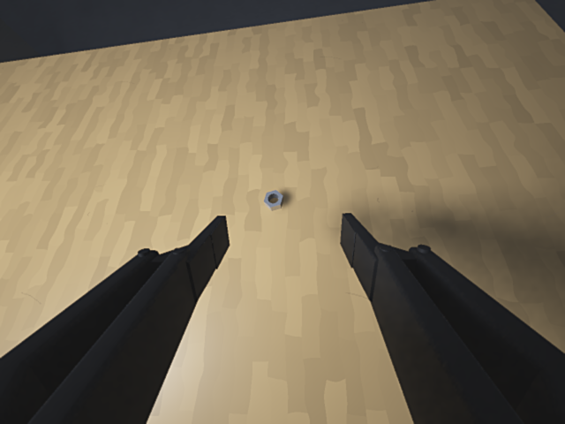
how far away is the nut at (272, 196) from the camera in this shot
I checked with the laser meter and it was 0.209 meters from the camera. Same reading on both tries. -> It's 0.209 meters away.
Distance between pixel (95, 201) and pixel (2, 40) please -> 1.846 meters
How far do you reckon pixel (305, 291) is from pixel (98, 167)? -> Straight line: 0.288 meters.
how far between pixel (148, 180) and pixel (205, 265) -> It comes to 0.203 meters.
